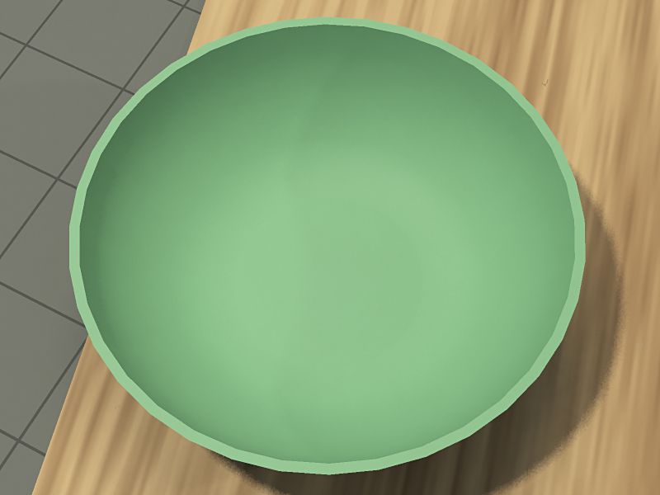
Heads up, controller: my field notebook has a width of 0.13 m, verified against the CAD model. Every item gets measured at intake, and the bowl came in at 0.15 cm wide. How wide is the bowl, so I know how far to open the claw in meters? That 0.15 cm doesn't fit this picture. I'd estimate 0.148 m.
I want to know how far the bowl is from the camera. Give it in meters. 0.397 m.
